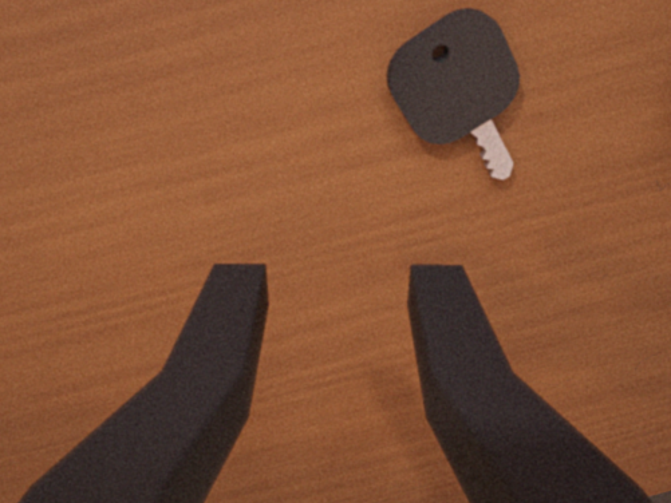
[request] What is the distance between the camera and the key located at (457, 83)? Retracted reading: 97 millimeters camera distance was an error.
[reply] Estimated at 122 millimeters.
